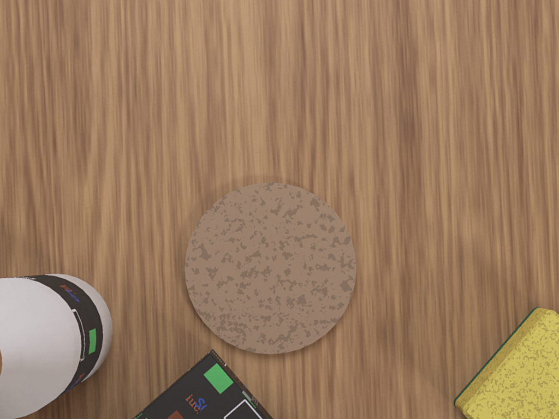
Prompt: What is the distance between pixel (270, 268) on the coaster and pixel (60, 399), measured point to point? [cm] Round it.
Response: 13 cm.

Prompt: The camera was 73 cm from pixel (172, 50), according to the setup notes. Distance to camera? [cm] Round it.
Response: 73 cm.

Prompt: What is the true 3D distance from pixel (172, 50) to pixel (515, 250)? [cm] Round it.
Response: 21 cm.

